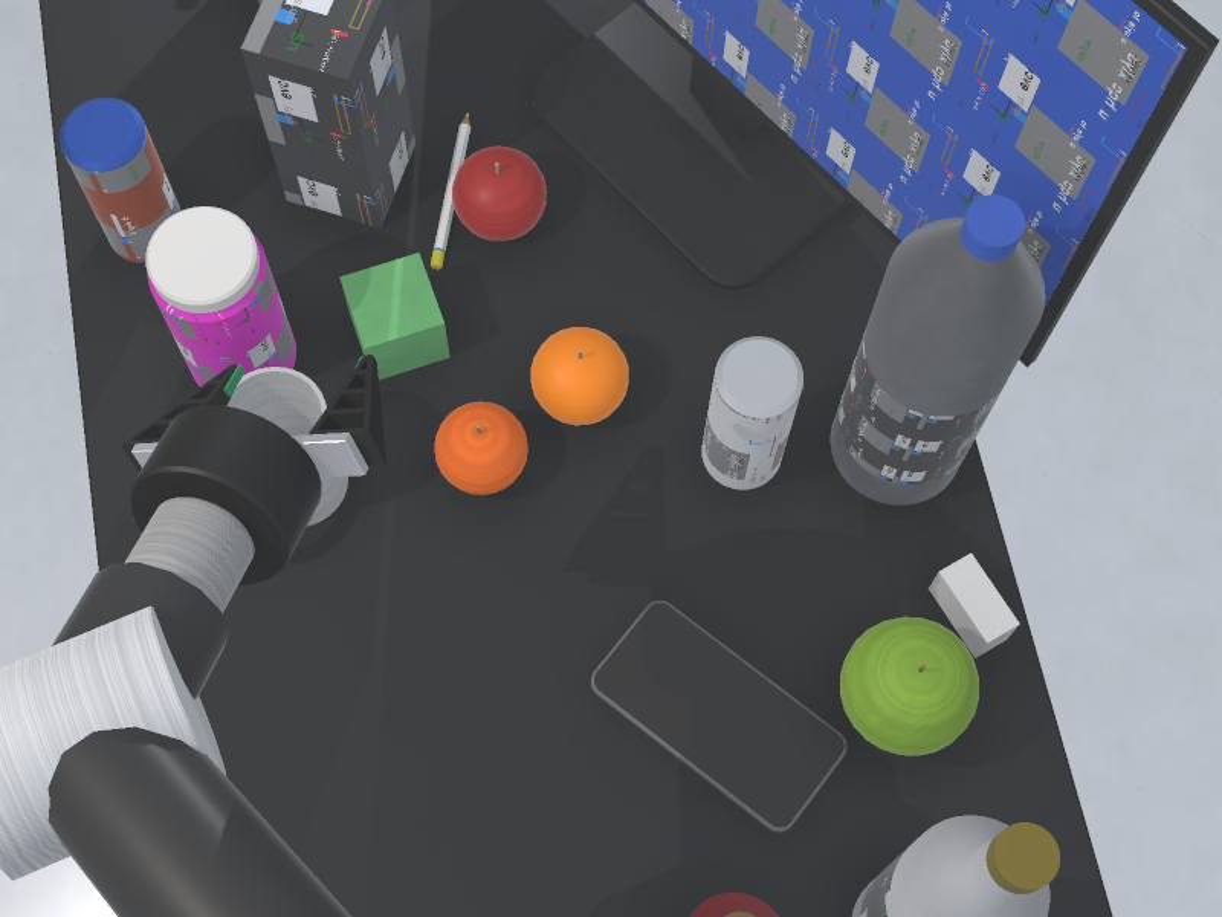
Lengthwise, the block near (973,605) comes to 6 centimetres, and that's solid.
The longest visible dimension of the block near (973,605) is 6 centimetres.
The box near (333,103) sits 122 centimetres from the camera.
